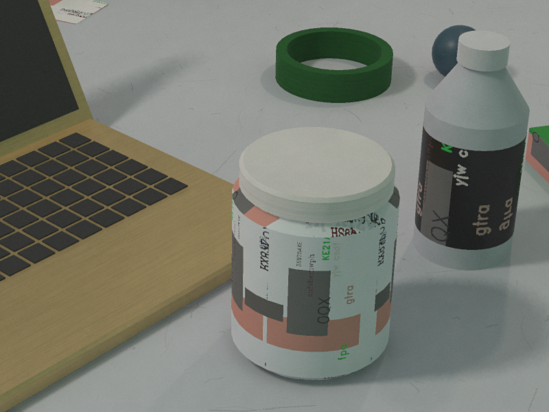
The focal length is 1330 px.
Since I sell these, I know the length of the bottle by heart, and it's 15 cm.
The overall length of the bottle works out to 15 cm.
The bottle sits 79.6 cm from the camera.
